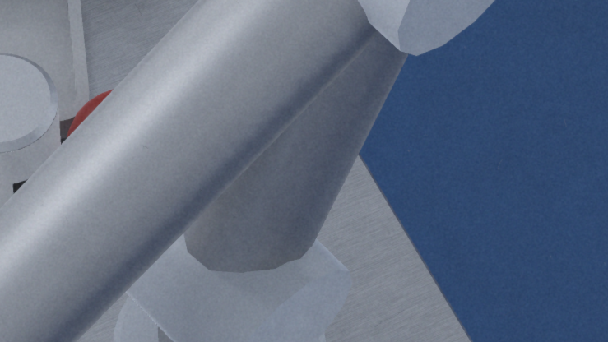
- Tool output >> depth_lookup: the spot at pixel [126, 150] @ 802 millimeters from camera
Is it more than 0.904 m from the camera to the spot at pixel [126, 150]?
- Nope.
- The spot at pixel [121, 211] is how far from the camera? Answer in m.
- It's 0.806 m away.
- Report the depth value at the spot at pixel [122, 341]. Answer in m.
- It's 0.989 m away.
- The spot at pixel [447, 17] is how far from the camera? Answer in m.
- Depth: 0.798 m.
